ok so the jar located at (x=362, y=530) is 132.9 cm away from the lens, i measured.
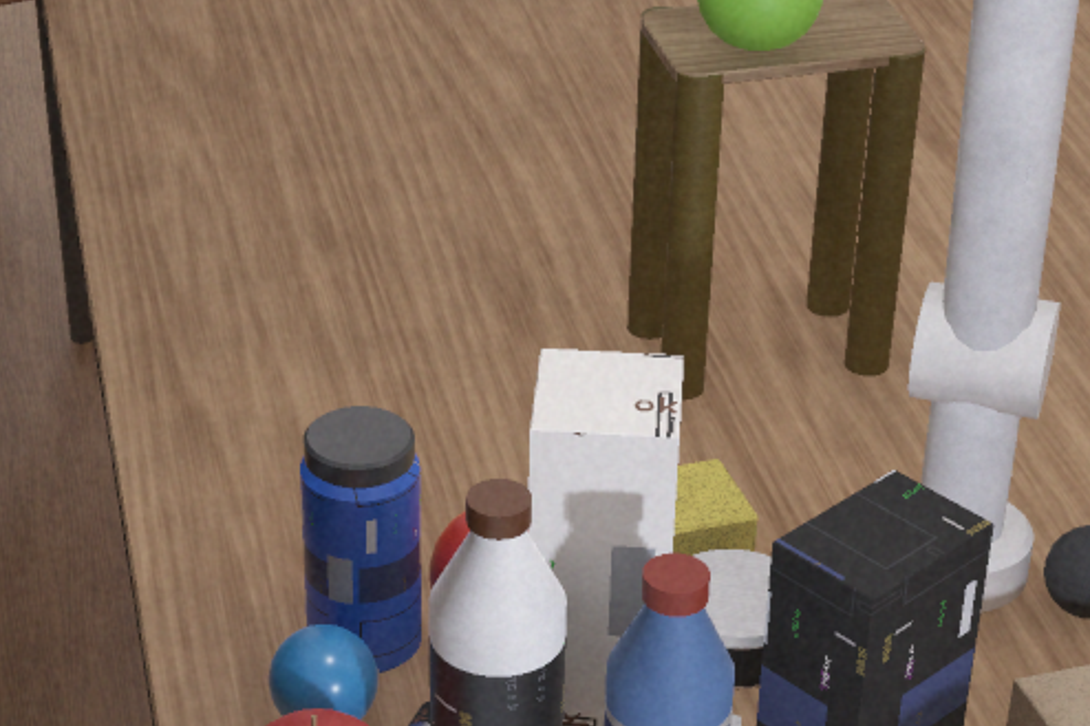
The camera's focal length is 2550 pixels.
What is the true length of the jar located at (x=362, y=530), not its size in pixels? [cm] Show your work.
Distance = 132.9 cm (given)
Edges: (356, 406), (366, 642)
Size in the image = √((366 - 356)² + (642 - 406)²) = 236 px
Physical size = distance × size in the image / focal length = 132.9 × 236 / 2550 = 12.3 cm
